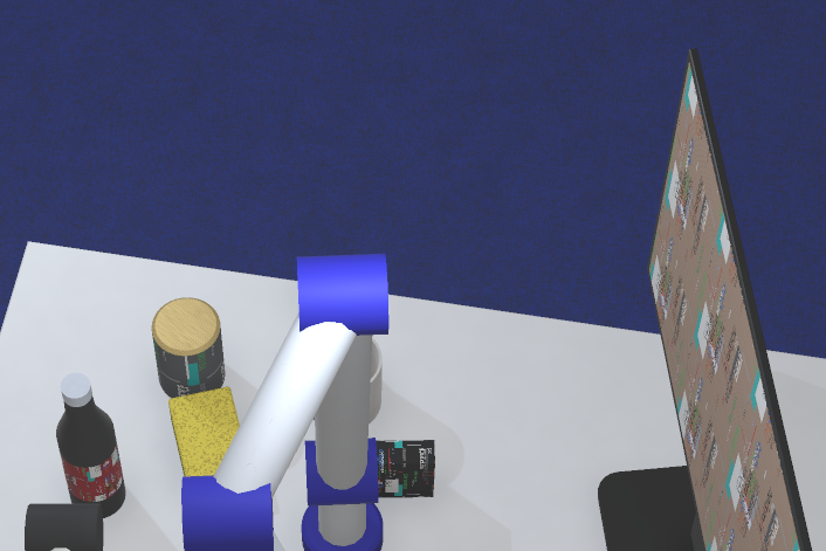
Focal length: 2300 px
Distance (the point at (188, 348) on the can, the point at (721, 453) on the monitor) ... 0.59 m
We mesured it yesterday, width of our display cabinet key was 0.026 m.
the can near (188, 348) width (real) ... 0.07 m
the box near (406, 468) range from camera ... 2.43 m
